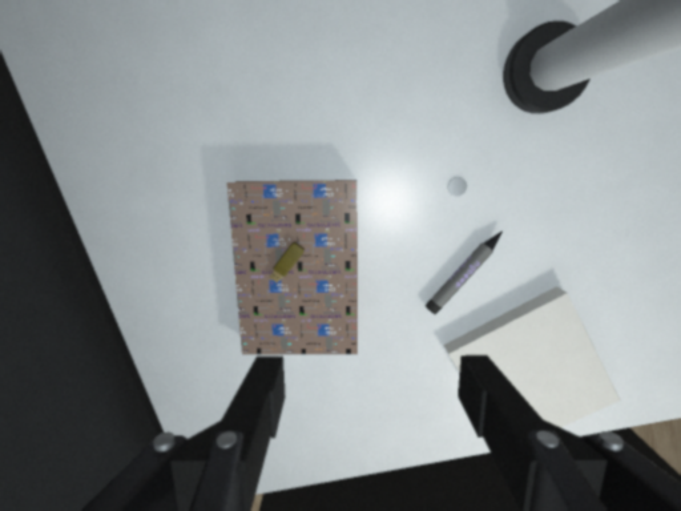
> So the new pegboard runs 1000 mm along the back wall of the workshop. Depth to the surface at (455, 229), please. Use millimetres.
449 mm
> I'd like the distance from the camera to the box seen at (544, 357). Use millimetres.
461 mm
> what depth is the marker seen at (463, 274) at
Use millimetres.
444 mm
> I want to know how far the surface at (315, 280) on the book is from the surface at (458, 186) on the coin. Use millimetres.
206 mm
